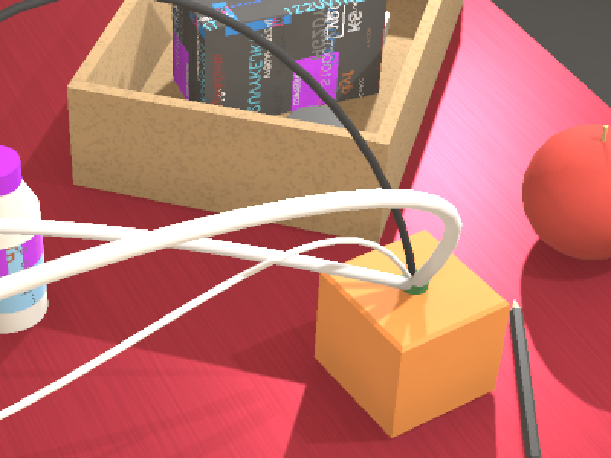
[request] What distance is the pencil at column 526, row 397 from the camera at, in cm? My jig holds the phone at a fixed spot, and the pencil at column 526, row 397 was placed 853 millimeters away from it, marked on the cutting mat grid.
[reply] 85.3 cm
